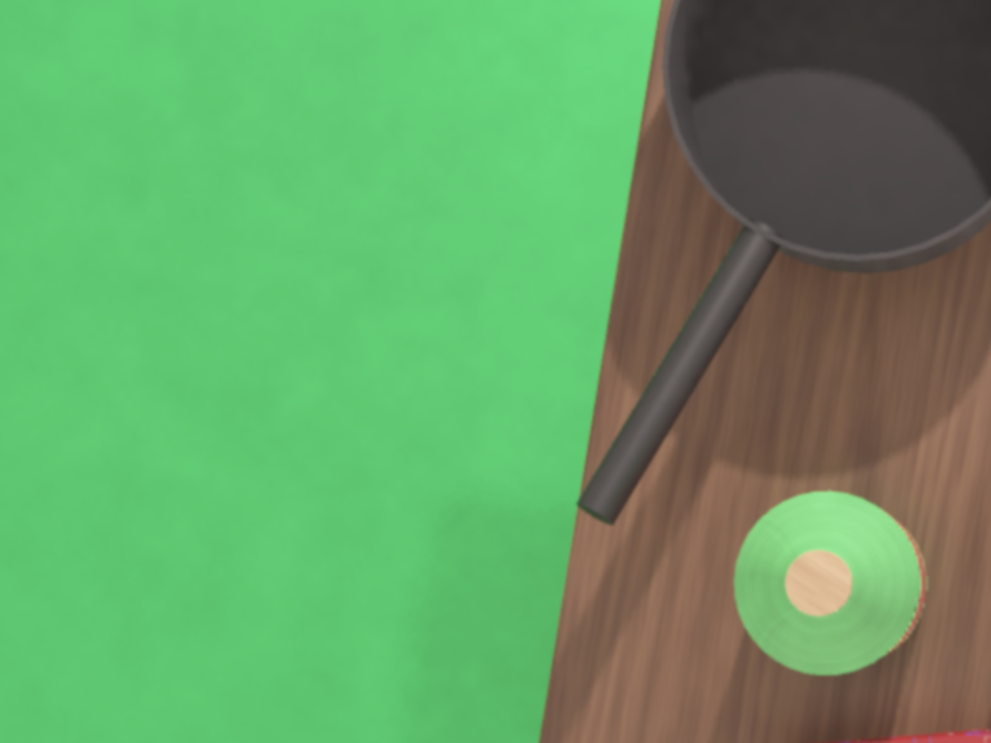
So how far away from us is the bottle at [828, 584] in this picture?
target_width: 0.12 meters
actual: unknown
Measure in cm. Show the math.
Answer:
Real size ≈ 8.9 cm
Opposite edges: (750, 532), (905, 635)
Size in pixels = sqrt((905 - 750)^2 + (635 - 532)^2) = 186 px
Focal length ≈ 3820 px
Distance from the camera = focal length * real size / size in pixels = 3820 * 8.9 / 186 = 182.8 cm
